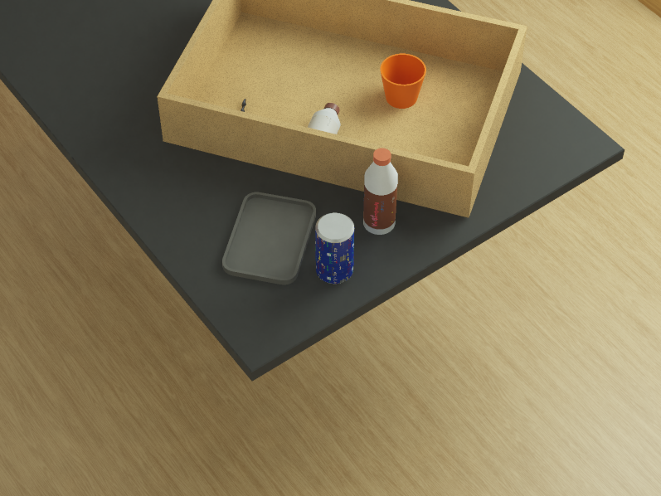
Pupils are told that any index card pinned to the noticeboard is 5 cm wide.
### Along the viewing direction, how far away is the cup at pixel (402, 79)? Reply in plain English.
Somewhere near 272 cm.

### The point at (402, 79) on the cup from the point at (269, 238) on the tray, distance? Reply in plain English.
Somewhere around 46 cm.

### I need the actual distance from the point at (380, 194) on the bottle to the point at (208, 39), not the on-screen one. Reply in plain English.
Roughly 54 cm in a straight line.

